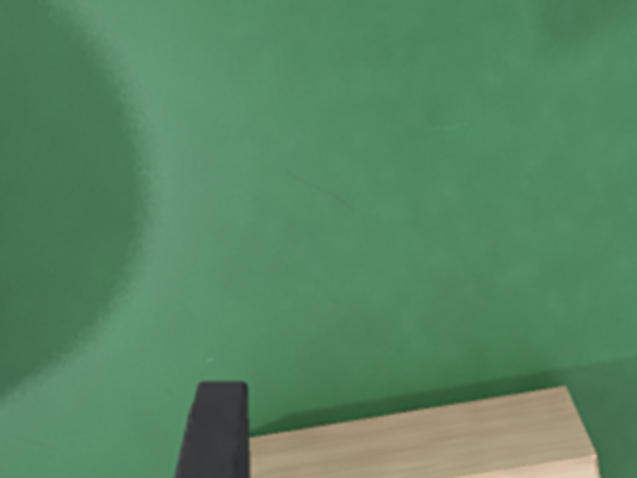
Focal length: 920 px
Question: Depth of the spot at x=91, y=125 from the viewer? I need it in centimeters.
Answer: Approximately 19.8cm.

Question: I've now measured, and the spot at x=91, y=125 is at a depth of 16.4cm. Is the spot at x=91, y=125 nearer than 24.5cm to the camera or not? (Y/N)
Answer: Y.

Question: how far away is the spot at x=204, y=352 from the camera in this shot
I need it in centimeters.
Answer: Approximately 18.1cm.

